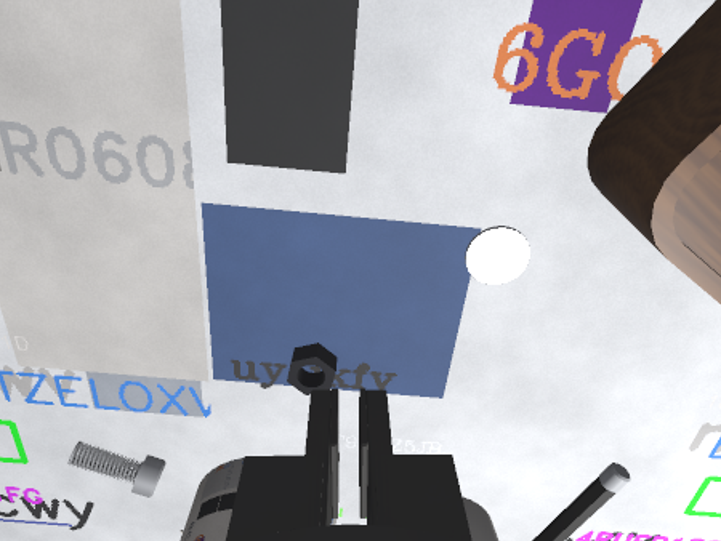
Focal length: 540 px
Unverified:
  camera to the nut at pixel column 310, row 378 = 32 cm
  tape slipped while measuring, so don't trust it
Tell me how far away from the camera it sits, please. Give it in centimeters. 24 cm
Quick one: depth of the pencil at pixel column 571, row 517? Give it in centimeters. 27 cm
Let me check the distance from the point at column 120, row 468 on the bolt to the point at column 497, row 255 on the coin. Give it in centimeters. 20 cm
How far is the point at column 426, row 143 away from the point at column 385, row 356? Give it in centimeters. 9 cm
